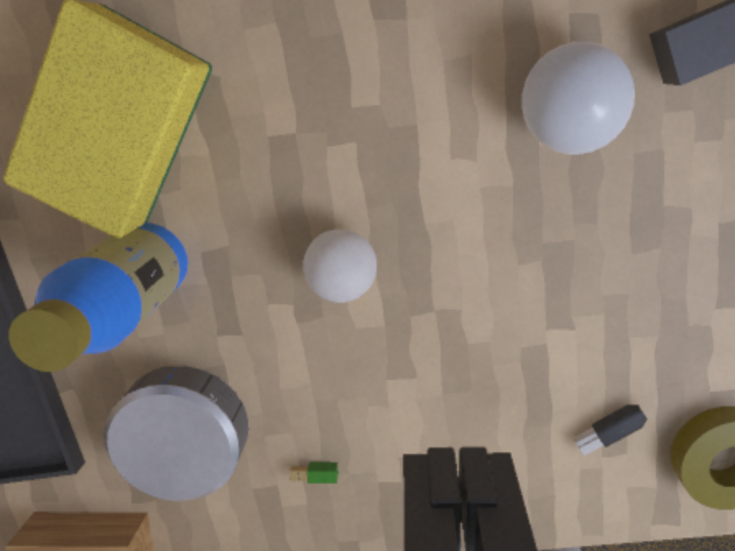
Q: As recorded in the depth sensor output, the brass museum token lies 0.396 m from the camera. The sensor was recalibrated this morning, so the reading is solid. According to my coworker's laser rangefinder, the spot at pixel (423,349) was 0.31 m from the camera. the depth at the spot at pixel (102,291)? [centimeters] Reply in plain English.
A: The z-distance from the camera to the spot at pixel (102,291) is 23.5 centimetres.
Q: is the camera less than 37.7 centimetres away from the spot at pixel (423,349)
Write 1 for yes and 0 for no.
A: 1
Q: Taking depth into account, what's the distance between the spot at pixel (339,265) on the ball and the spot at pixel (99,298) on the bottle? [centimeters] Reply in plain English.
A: From the spot at pixel (339,265) on the ball to the spot at pixel (99,298) on the bottle it is 9.1 centimetres.
